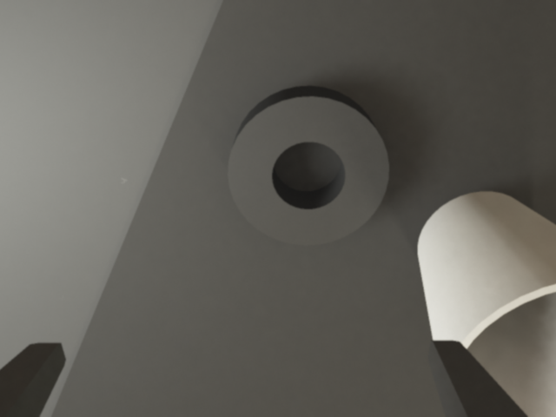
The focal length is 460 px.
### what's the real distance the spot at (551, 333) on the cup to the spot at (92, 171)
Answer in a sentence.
Between the spot at (551, 333) on the cup and the spot at (92, 171), the distance is 22.7 cm.

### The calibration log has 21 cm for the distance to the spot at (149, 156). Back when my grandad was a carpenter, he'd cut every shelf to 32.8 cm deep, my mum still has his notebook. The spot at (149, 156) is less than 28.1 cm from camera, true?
Yes

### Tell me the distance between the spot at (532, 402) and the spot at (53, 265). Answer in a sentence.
As the crow flies, the spot at (532, 402) to the spot at (53, 265) is 22.8 cm.

